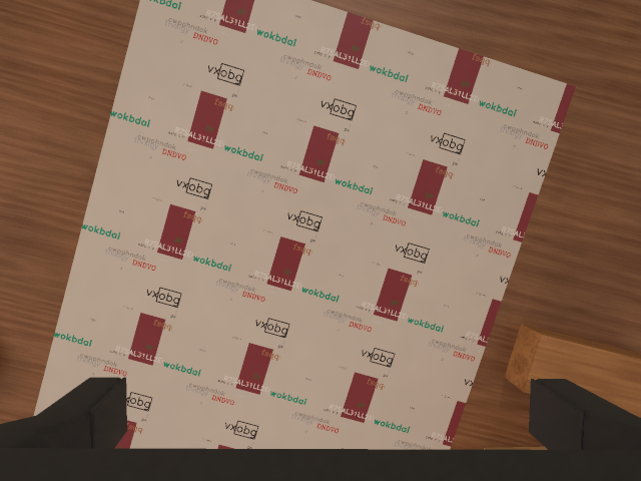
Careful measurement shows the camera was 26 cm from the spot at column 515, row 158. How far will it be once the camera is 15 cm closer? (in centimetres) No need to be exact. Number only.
11
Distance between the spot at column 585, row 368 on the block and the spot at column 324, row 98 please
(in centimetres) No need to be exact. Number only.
20
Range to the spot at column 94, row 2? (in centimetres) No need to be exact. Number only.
23
